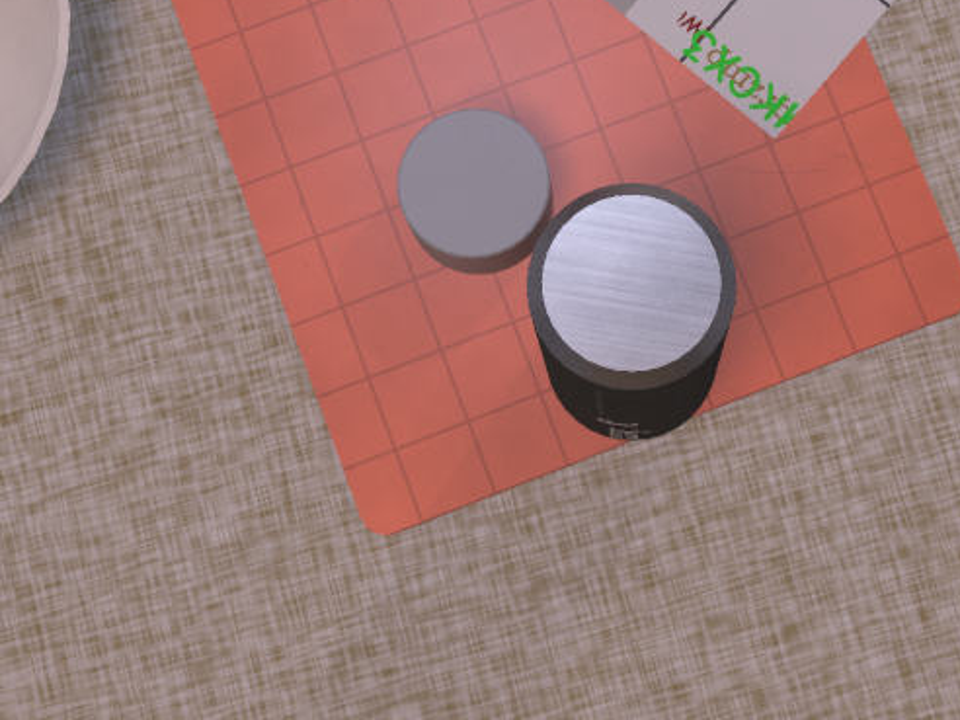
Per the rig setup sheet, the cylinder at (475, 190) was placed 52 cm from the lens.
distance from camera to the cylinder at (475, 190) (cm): 52
